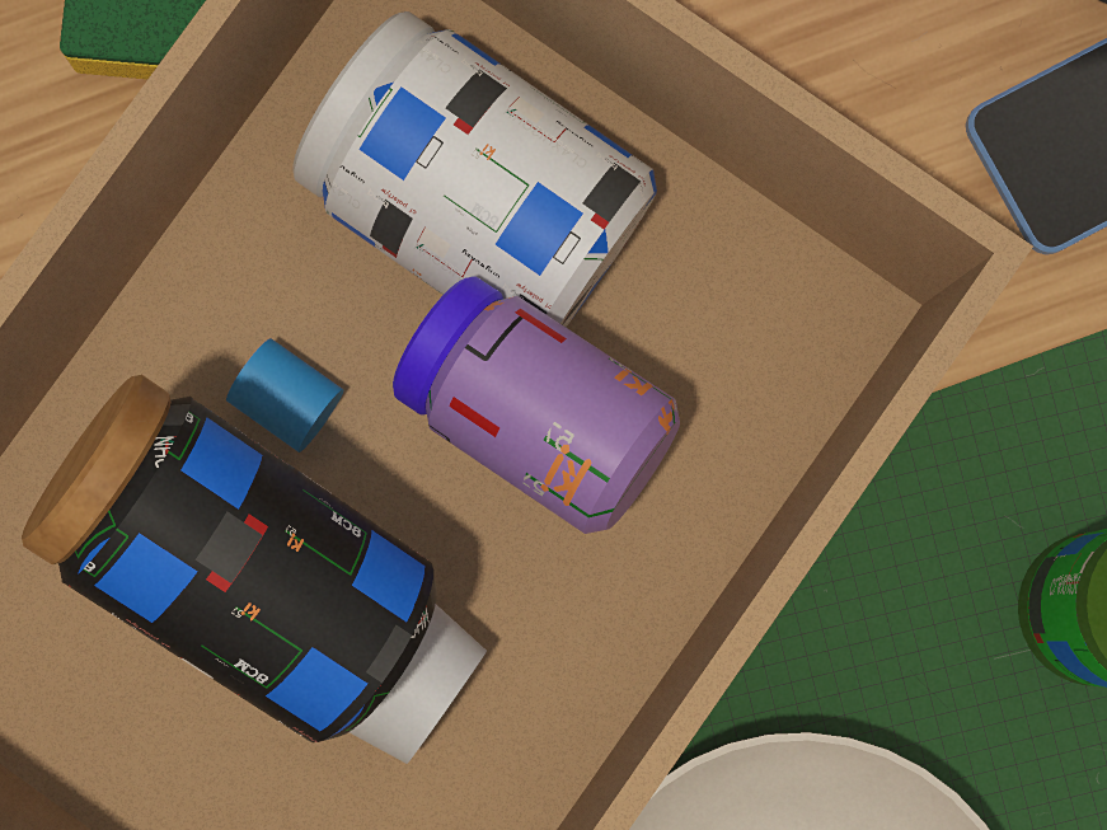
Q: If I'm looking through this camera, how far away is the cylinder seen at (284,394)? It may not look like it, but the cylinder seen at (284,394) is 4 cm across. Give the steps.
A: Actual span = 4.0 cm (from the question)
Endpoints: (244, 366), (324, 422)
Apparent span = √((324 - 244)² + (422 - 366)²) = 98 px
Focal length ≈ 2020 px
Distance from the camera = focal length · actual span / apparent span = 2020 · 4.0 / 98 = 82.4 cm
